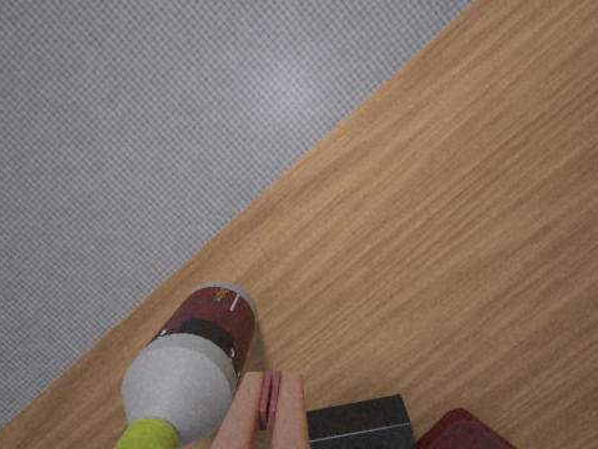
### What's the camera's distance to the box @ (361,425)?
12.7 inches.

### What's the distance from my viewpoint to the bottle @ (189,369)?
8.5 inches.

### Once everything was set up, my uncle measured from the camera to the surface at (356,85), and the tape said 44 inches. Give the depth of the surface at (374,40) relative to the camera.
42.8 inches.

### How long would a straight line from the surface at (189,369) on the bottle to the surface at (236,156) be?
40.4 inches.

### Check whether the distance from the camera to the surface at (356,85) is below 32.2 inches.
No.

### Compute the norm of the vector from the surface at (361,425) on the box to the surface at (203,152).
40.5 inches.

